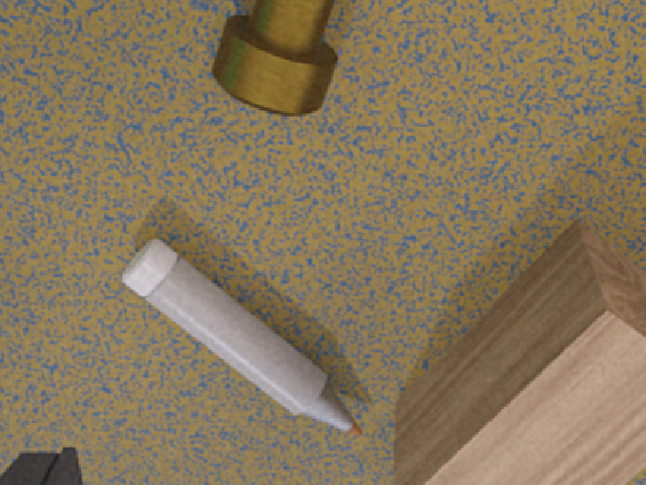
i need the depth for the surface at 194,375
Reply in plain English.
329 millimetres, roughly.
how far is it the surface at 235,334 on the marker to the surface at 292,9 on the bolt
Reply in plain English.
They're about 105 millimetres apart.
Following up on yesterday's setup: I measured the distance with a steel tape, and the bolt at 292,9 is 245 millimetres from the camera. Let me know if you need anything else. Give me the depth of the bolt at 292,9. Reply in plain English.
That's 245 millimetres.
